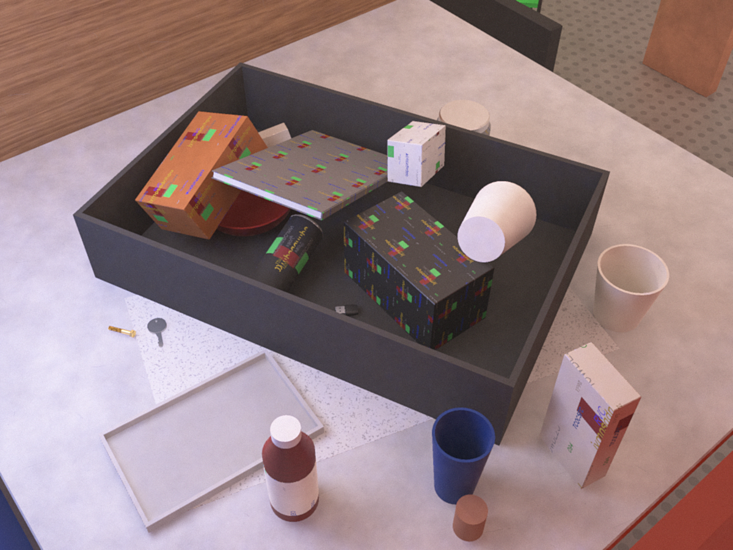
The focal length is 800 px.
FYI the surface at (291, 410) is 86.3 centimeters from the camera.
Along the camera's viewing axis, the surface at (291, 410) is 86.3 centimeters out.
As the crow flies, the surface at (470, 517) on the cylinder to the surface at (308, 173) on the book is 44.2 centimeters.
